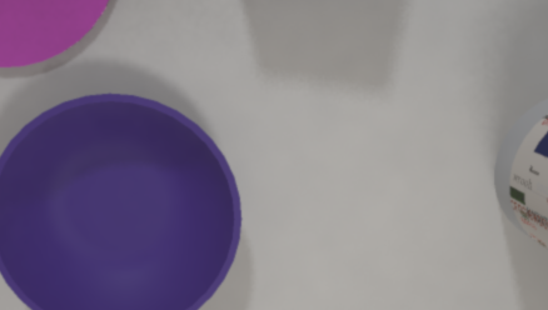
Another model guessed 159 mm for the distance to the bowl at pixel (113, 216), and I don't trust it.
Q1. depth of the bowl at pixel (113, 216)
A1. 307 mm

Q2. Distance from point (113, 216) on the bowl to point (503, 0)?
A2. 185 mm

